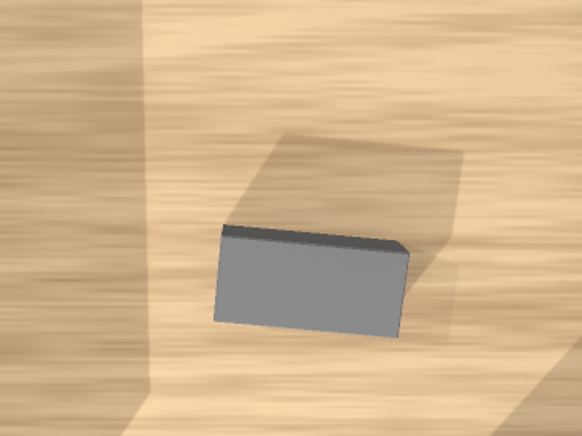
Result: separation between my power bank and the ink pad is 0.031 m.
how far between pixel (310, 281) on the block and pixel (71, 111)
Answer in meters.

They're about 0.111 m apart.

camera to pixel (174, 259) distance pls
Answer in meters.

Somewhere near 0.255 m.

